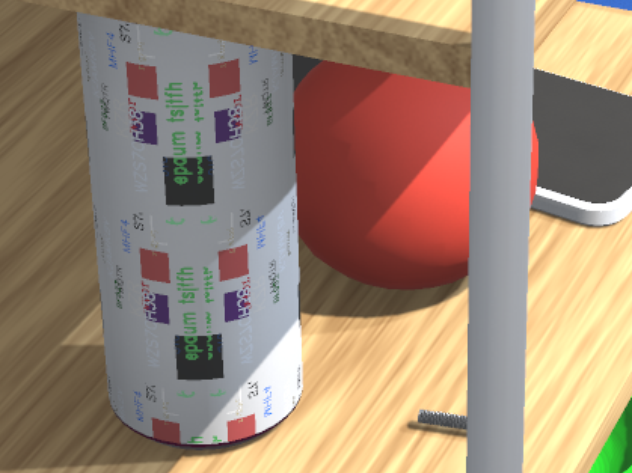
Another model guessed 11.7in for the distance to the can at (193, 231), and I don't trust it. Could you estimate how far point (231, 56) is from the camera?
Depth: 22.4in.

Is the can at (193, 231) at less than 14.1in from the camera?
no

